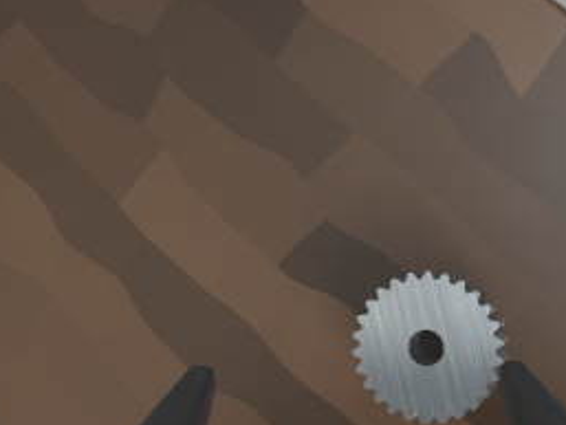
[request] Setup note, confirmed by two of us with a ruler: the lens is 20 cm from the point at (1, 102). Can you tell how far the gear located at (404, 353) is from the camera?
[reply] 15.4 cm.
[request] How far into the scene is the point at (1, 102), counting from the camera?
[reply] 20 cm.
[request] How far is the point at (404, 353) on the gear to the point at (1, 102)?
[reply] 11 cm.
